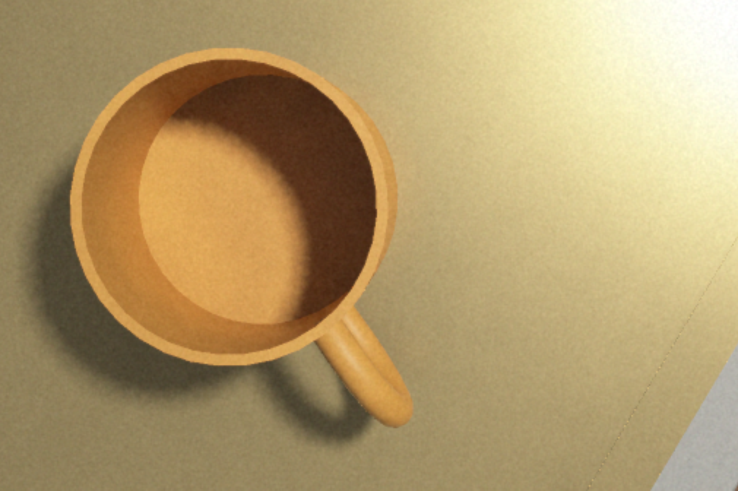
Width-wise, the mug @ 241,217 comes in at 8.6 cm.
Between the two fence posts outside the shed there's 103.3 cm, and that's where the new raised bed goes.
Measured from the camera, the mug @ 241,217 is 46.9 cm away.
